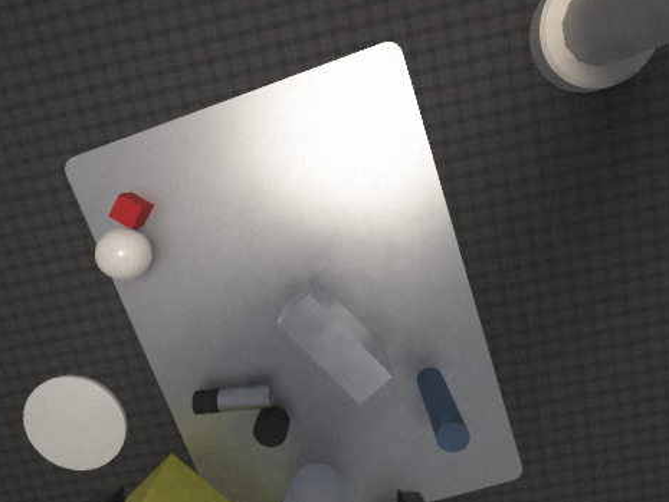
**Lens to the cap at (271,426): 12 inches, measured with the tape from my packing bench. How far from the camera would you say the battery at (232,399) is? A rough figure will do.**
12 inches.

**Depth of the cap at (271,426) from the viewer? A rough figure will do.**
It's 12 inches.

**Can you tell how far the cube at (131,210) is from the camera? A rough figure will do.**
Depth: 11 inches.

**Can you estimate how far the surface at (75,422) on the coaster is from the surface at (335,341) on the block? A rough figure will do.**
I get 9 inches.

